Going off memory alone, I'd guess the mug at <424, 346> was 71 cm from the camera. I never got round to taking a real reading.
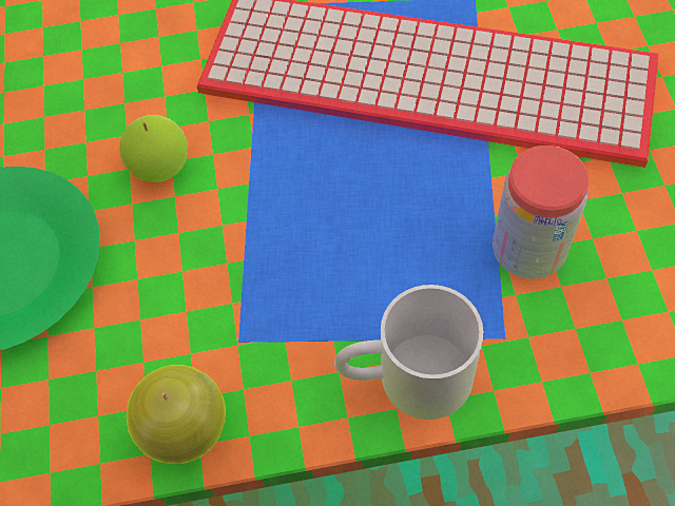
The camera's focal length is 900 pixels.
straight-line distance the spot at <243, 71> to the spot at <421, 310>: 33 cm
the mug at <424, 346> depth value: 75 cm
